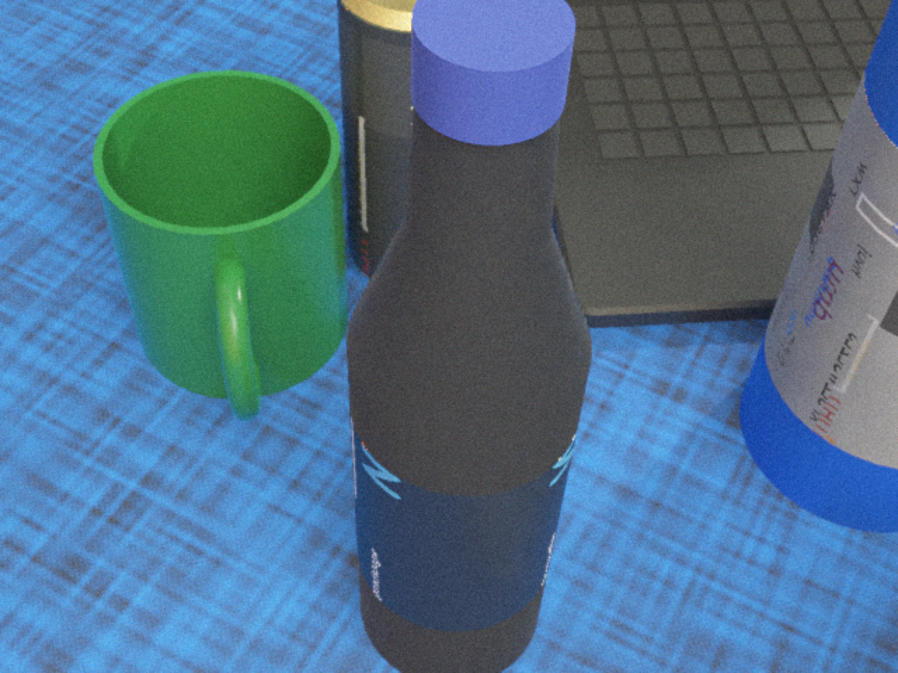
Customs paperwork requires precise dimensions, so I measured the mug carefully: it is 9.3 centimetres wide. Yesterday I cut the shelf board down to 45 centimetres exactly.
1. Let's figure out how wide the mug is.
9.3 centimetres
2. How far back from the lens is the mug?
54.3 centimetres
